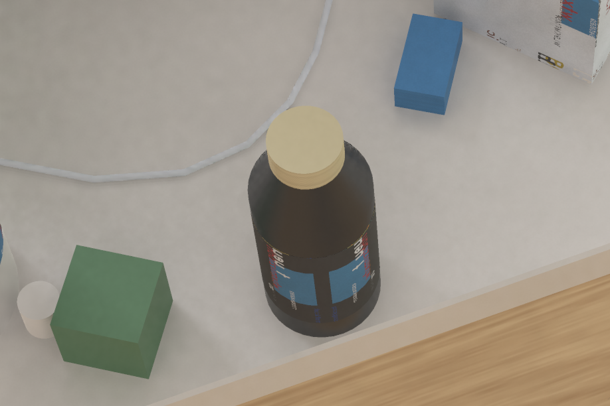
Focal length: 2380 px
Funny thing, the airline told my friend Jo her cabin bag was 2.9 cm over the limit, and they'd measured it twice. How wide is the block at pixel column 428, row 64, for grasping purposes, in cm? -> 2.5cm
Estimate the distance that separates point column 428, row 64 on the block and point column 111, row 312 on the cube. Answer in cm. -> 18.6cm
